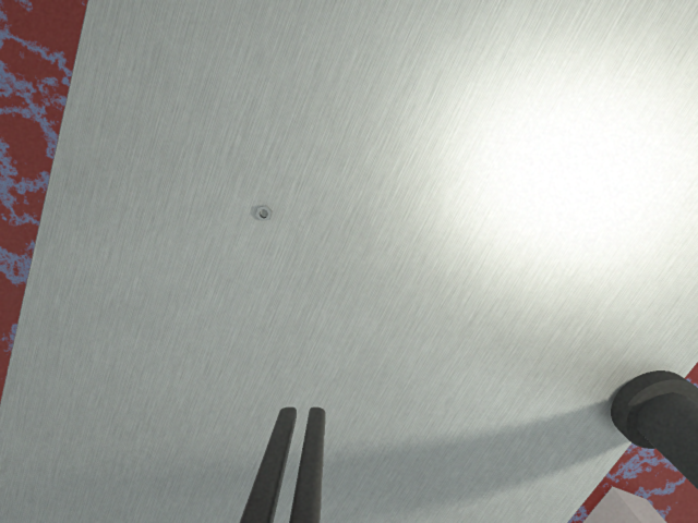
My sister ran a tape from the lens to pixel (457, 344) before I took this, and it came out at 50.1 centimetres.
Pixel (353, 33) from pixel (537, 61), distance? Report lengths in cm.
20
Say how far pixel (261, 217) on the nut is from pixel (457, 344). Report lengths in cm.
30.6
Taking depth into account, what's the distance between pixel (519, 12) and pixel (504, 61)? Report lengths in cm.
4.7
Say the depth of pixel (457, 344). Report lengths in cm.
50.1
